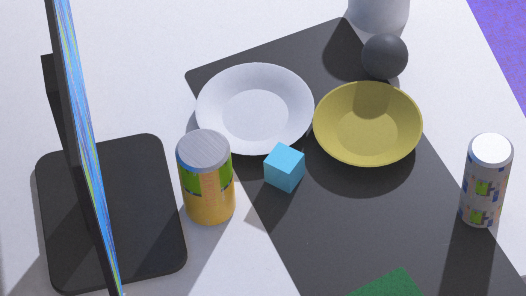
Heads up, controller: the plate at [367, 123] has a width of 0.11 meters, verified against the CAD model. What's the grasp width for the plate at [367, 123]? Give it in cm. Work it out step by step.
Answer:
Real size ≈ 11.0 cm (your figure)
So the width is 11.0 cm.
